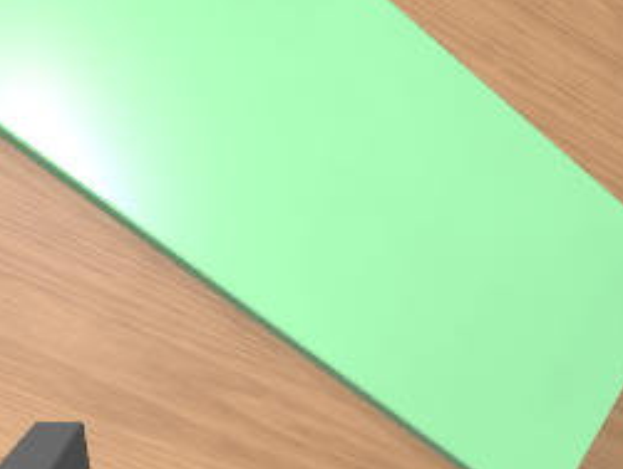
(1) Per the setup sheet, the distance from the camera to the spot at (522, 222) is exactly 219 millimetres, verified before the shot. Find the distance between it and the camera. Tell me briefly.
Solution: The stated value is 219 millimetres.
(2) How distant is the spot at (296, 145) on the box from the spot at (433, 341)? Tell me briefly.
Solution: 68 millimetres
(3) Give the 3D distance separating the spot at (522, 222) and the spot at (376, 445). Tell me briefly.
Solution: It comes to 84 millimetres.
